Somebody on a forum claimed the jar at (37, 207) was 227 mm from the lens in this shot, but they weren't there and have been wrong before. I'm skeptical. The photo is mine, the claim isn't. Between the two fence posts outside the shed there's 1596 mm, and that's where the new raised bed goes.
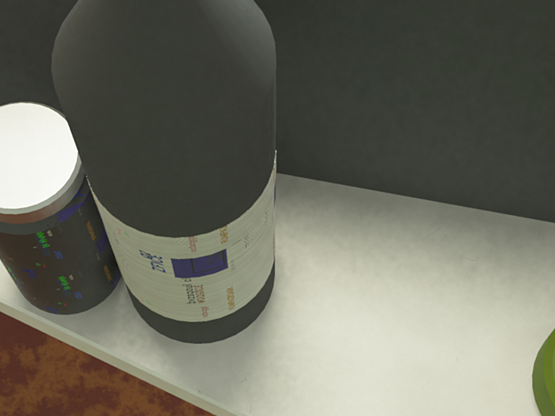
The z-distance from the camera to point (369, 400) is 592 mm.
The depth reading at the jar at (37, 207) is 486 mm.
